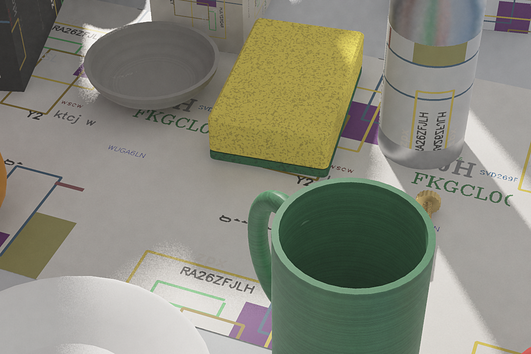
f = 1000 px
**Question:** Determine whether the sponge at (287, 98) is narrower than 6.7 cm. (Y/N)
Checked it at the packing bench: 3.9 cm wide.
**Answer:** Y

